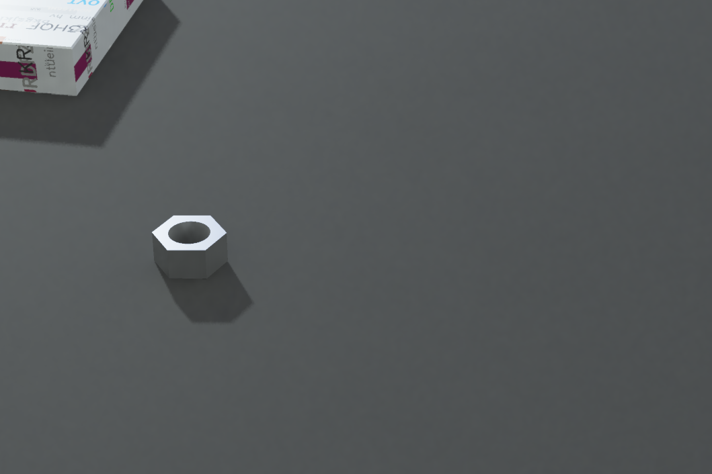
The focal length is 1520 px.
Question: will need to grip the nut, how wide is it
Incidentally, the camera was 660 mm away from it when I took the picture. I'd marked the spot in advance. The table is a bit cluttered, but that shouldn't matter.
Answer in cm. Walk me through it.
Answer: Distance from the camera ≈ 66.0 cm, as given
Edge pixels: (153, 247), (226, 247)
Size in the image = 226 − 153 = 73 px
Real size = distance from the camera × size in the image ÷ focal length = 66.0 × 73 ÷ 1520 = 3.2 cm
